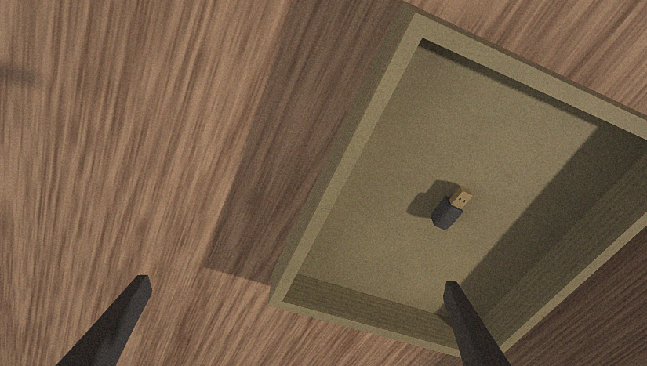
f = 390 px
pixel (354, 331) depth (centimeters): 33.9
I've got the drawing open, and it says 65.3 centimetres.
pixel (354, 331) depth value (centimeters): 65.3
